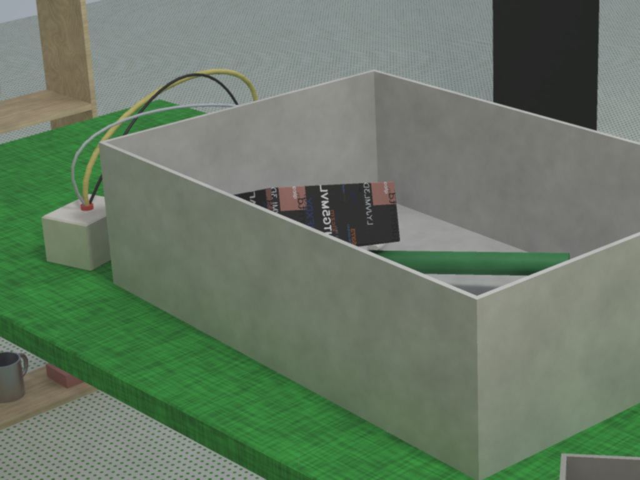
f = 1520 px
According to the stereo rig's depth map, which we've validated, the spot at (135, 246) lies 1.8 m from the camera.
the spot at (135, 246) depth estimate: 1.8 m
